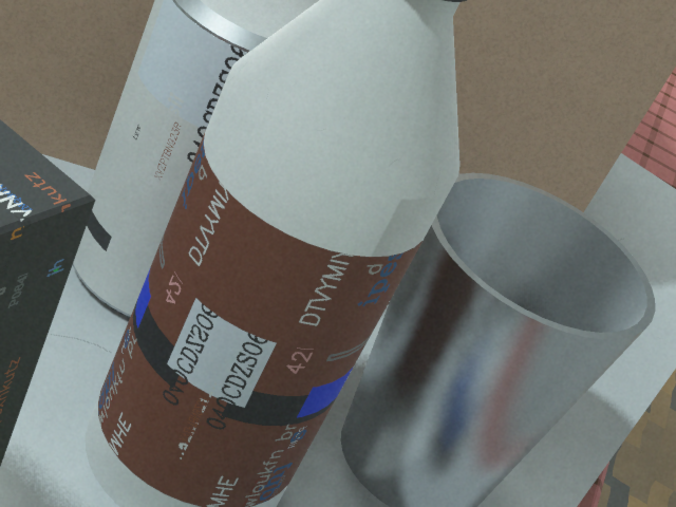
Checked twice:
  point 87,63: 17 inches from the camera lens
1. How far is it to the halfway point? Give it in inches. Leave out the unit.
8.5
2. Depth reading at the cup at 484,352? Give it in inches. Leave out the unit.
13.2
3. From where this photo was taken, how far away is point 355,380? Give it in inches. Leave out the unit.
16.6
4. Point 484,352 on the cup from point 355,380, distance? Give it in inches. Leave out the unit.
3.7
